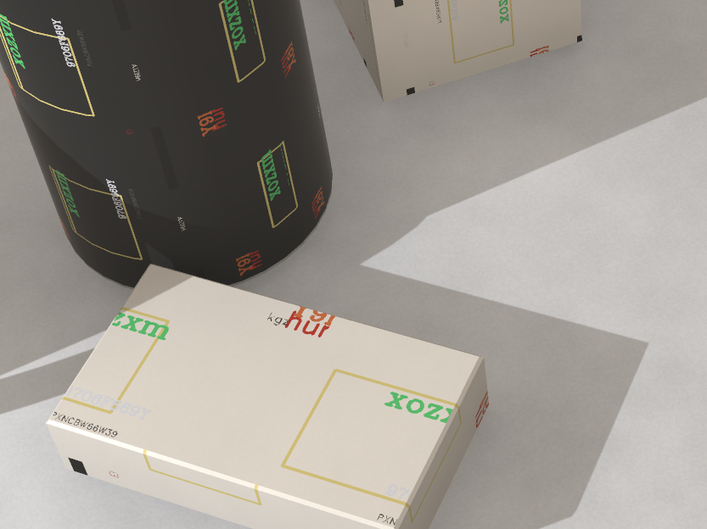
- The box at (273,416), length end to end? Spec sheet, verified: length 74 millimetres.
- 74 millimetres
